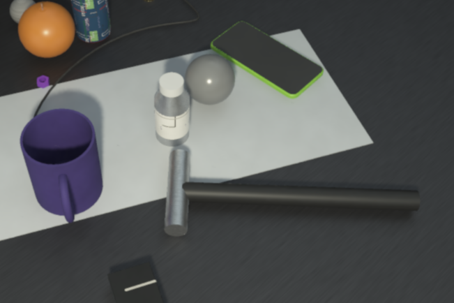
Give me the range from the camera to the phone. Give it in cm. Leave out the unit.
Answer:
95.6
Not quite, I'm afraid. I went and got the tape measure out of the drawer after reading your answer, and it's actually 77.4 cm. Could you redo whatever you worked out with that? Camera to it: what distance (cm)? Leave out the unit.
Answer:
77.4
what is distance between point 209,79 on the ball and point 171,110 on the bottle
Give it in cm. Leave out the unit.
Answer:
6.6
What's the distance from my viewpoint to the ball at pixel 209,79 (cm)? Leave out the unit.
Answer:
69.8
